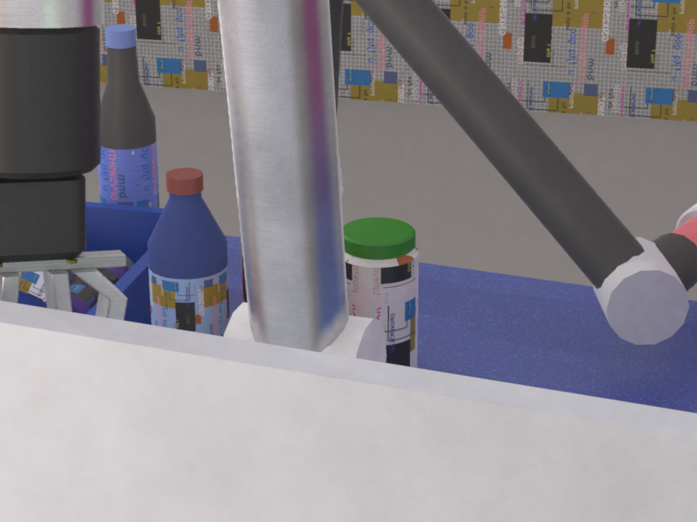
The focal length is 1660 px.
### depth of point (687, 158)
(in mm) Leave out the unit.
4409

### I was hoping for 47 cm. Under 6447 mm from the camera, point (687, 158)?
Yes.

